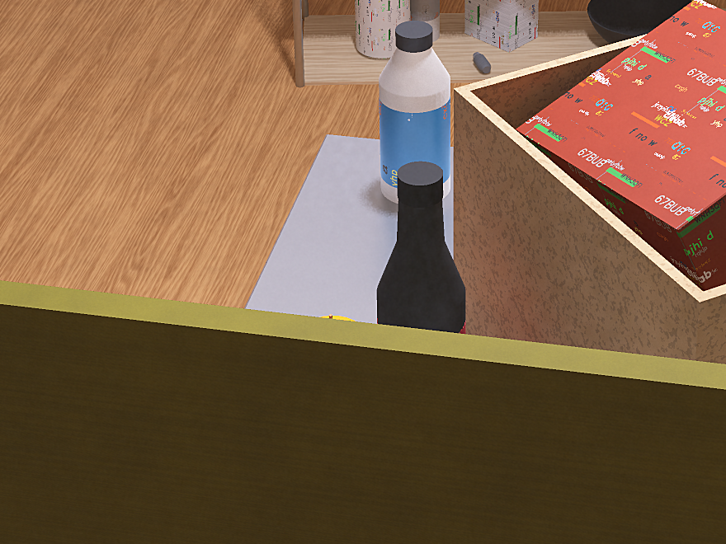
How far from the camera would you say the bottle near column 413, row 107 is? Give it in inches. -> about 71 in
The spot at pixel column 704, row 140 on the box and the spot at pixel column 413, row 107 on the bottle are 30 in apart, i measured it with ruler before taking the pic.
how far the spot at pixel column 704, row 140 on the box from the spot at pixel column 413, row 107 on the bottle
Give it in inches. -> 30 in
